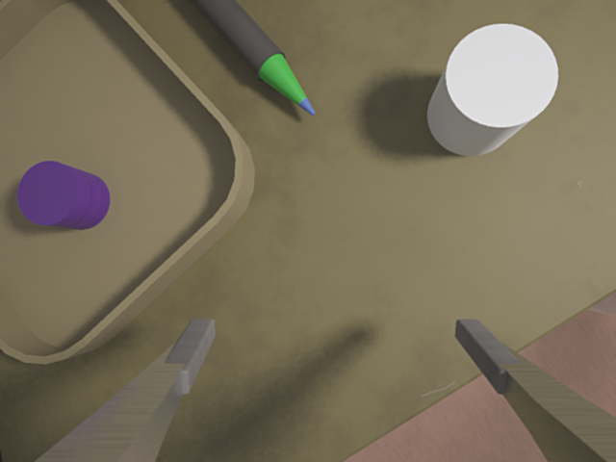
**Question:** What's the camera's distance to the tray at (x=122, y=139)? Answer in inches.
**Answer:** 9

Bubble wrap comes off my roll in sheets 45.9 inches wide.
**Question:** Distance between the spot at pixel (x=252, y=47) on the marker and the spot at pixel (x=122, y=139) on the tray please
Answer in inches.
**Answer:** 3.5

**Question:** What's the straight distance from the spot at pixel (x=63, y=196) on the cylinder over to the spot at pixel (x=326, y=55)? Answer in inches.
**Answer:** 6.1

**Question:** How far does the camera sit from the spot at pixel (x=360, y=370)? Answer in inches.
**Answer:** 8.1

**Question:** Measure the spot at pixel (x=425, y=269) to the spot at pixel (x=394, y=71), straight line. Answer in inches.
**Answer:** 4.2

